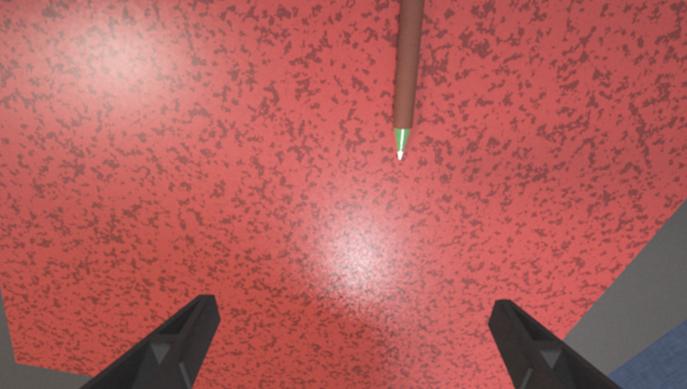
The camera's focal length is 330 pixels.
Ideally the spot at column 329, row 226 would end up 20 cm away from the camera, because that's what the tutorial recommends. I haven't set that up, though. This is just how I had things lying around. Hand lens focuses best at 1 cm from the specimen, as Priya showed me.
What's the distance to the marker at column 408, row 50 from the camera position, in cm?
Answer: 15.7 cm
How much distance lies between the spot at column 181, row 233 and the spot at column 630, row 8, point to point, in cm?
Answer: 28.3 cm
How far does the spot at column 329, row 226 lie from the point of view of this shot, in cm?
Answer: 21.8 cm
